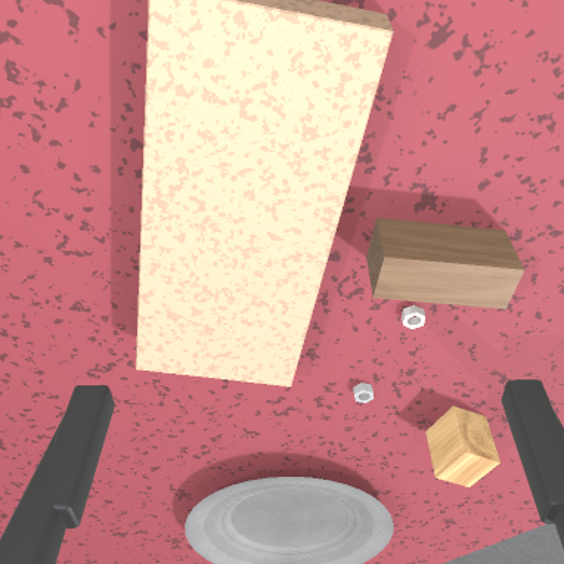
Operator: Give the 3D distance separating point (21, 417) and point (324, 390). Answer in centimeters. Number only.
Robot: 22.2
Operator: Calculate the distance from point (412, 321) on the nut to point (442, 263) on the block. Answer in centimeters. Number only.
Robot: 8
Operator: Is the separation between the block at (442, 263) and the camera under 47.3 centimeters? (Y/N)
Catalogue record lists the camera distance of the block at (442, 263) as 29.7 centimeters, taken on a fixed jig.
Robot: Y
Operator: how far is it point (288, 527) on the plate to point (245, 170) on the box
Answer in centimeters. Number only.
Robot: 38.4
